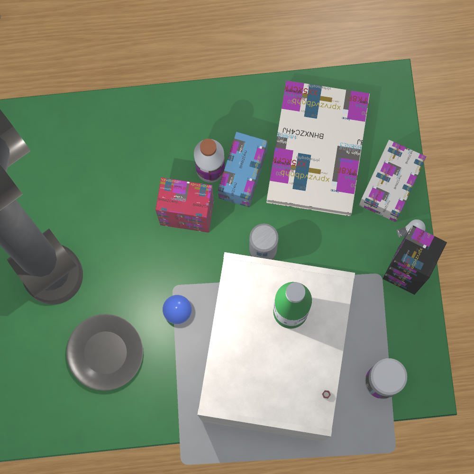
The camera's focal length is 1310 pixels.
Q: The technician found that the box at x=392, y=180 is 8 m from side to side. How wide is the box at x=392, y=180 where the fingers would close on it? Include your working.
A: 8 m can't be right, so I'll go by the picture.
Distance ≈ 250.1 cm
Opposite edges: (374, 172), (411, 189)
Size in the image = √((411 − 374)² + (189 − 172)²) = 41 px
Real size = distance × size in the image ÷ focal length = 250.1 × 41 ÷ 1310 = 7.8 cm
